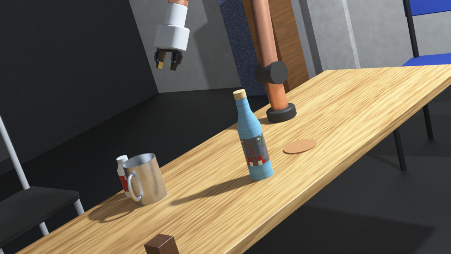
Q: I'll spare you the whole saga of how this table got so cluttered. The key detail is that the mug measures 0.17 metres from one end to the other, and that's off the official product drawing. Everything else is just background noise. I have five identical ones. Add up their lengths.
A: Going by the figure you gave, it's 0.85 metres.
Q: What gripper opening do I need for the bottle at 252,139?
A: 0.07 metres
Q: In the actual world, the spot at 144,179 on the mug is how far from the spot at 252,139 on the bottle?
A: 0.36 metres
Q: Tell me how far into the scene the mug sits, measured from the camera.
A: The depth is 1.75 metres.
